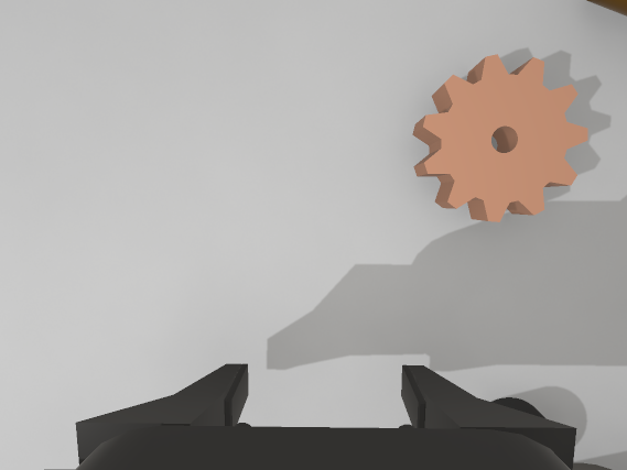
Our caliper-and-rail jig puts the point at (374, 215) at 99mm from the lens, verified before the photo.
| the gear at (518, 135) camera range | 85mm. |
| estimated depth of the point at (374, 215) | 99mm. |
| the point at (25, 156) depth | 101mm. |
